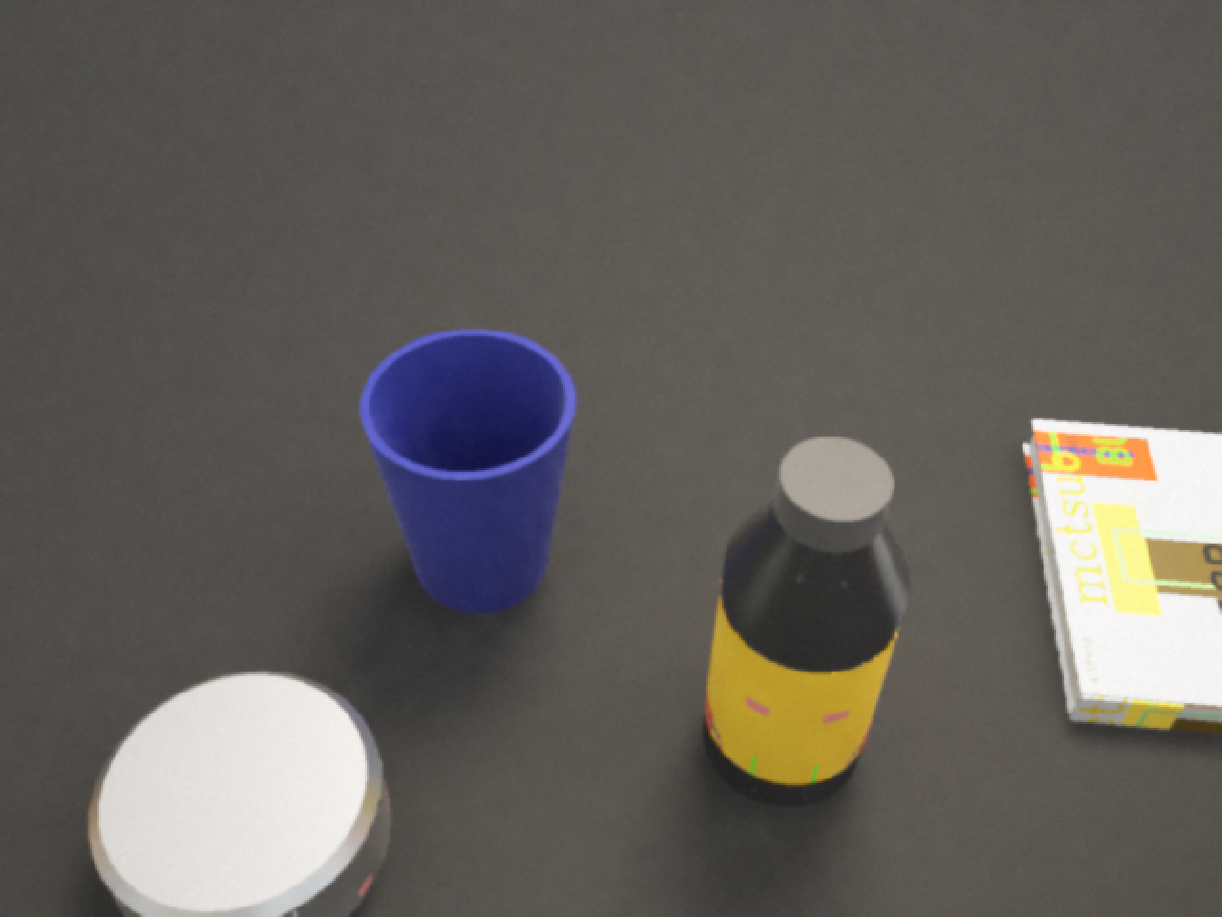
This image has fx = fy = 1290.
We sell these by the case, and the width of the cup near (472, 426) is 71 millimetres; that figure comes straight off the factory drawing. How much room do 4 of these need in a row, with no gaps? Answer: 284 millimetres.
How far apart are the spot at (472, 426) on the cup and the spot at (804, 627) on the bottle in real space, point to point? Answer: Approx. 185 millimetres.
